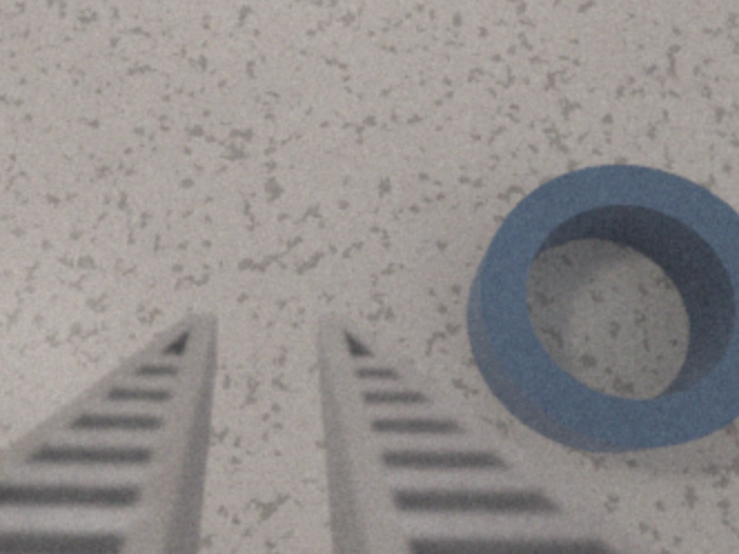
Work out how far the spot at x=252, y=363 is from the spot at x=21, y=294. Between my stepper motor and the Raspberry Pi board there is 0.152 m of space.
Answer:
0.117 m
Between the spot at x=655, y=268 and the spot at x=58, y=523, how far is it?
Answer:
0.371 m
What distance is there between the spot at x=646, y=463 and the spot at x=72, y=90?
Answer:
0.318 m
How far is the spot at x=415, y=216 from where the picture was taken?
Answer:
0.399 m
